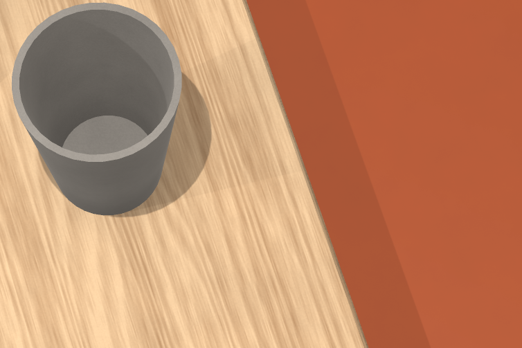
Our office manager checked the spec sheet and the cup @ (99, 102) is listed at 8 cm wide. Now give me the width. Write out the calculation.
Physical span ≈ 8.0 cm (given)
There's nothing to calculate: the width is 8.0 cm.
